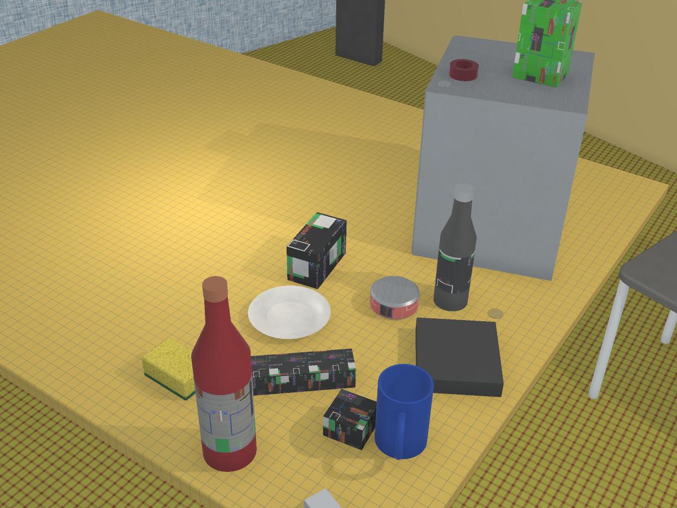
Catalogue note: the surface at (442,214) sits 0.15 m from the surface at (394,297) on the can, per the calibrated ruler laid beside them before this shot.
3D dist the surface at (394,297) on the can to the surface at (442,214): 0.15 m
